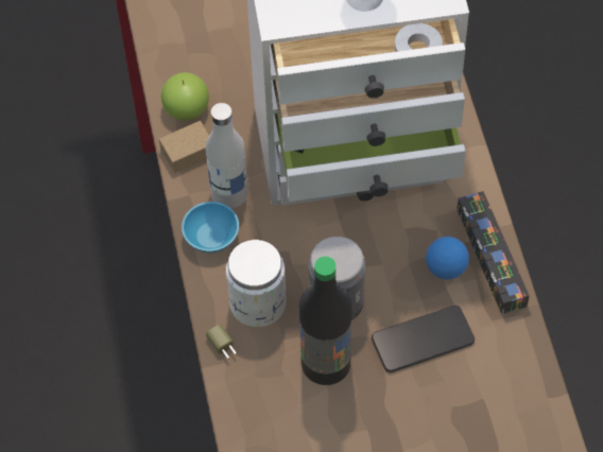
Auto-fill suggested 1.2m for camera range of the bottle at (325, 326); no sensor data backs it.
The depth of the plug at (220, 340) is 2.56m.
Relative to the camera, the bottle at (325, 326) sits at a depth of 2.38m.
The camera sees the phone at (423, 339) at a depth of 2.57m.
